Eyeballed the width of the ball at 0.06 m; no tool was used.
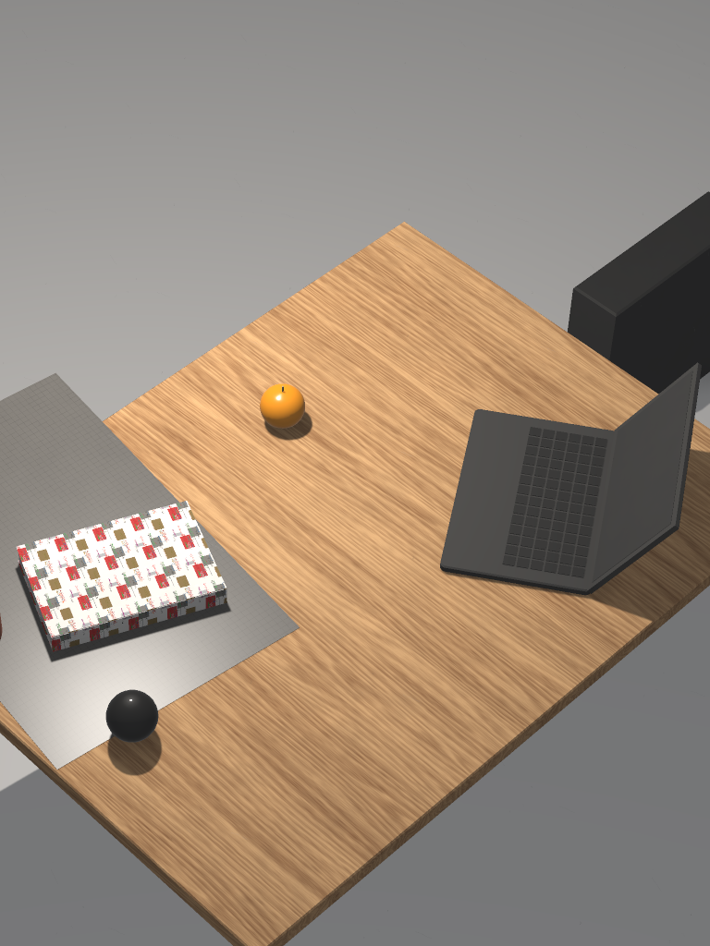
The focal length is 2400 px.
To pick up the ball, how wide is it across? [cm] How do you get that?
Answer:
Depth ≈ 302.7 cm
Edges: (114, 733), (150, 697)
Size in the image = √((150 − 114)² + (733 − 697)²) = 51 px
True size = depth × size in the image ÷ focal length = 302.7 × 51 ÷ 2400 = 6.4 cm
